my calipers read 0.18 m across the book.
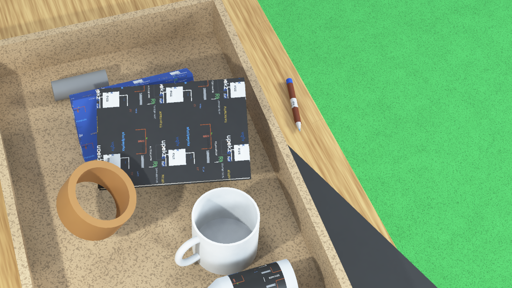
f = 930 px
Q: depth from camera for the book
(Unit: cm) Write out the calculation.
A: Physical span ≈ 18.0 cm (given)
Edges: (168, 83), (175, 184)
Span in the image = √((175 − 168)² + (184 − 83)²) = 101 px
Depth = focal length × physical span / span in the image = 930 × 18.0 / 101 = 165.7 cm
